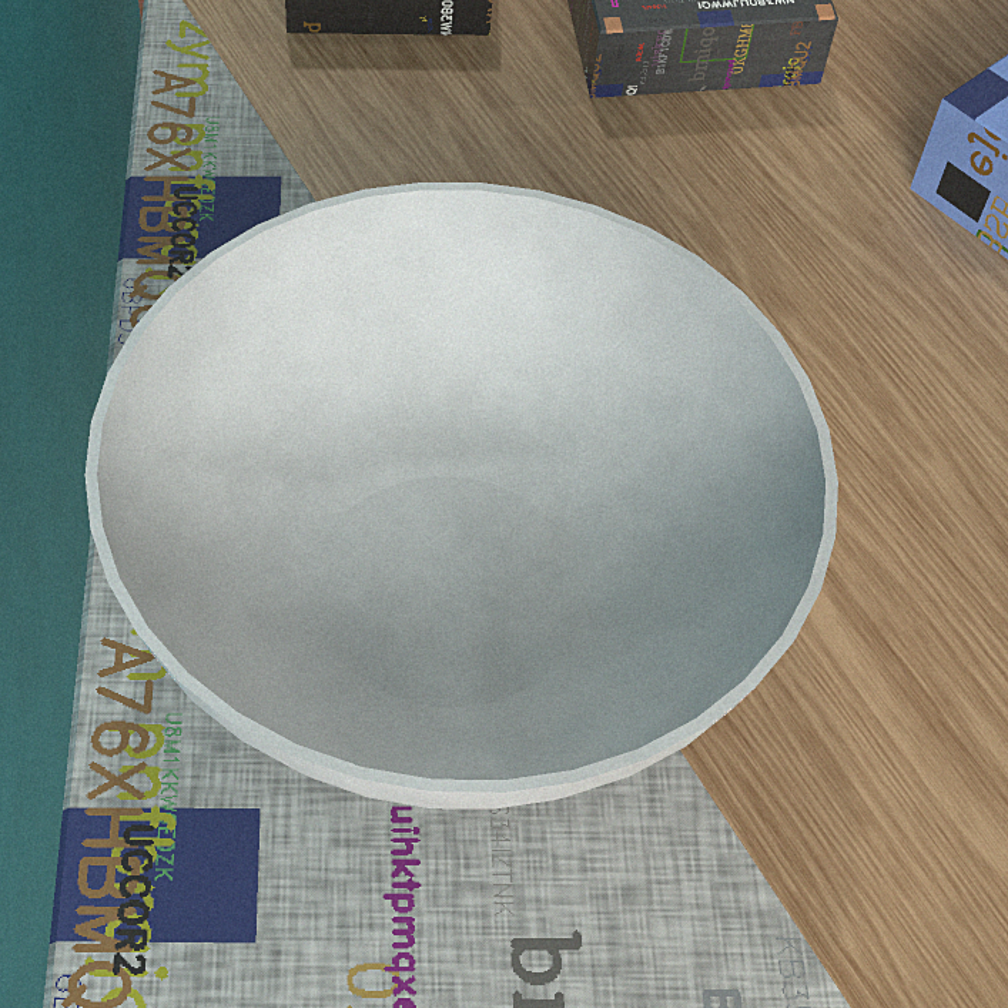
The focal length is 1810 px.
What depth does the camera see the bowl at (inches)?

Maybe 20.6 inches.

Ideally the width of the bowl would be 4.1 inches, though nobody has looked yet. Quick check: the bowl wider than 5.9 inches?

yep

